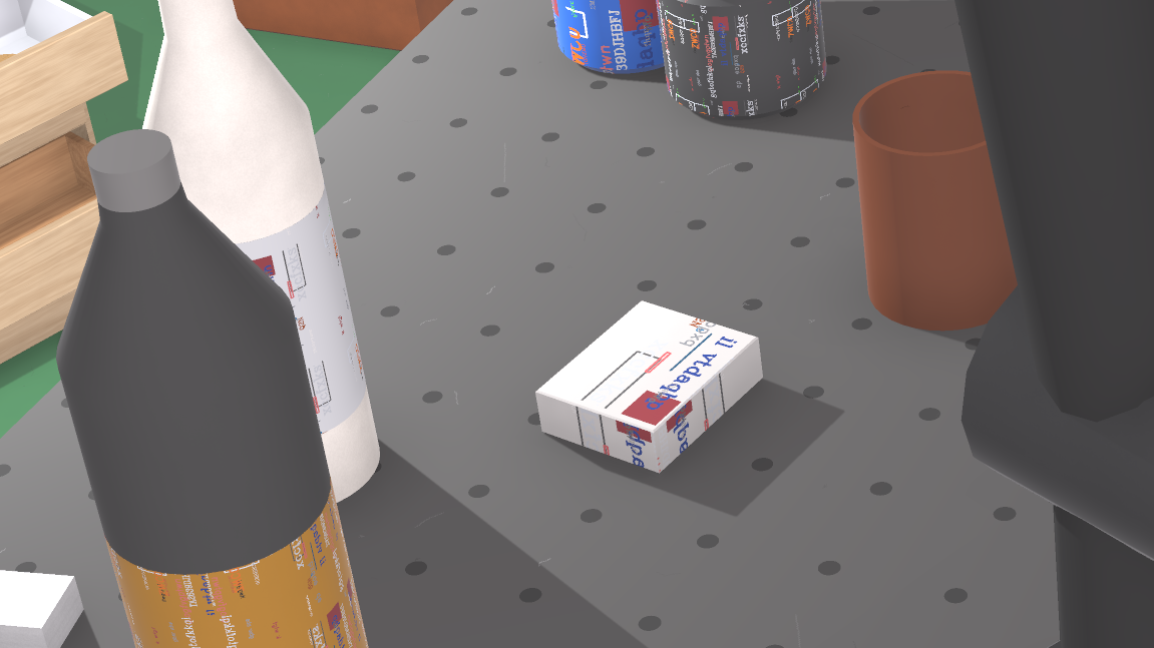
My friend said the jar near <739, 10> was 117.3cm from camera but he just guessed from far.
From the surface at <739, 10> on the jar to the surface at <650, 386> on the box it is 28cm.
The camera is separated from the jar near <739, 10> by 156.2cm.
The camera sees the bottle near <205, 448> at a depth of 105cm.
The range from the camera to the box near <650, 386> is 136.7cm.
